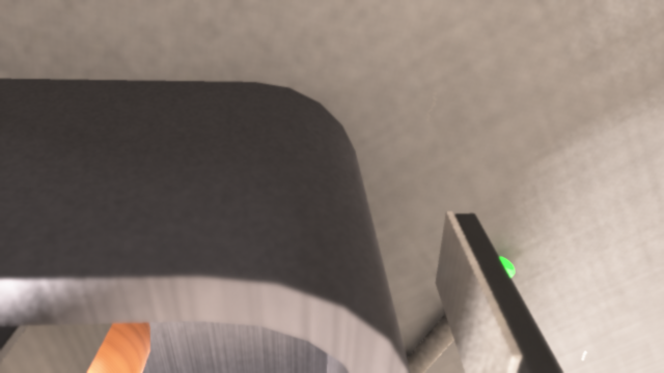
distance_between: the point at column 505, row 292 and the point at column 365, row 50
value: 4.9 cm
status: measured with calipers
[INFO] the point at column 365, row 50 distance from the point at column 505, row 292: 4.9 cm.
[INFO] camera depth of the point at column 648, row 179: 10.1 cm.
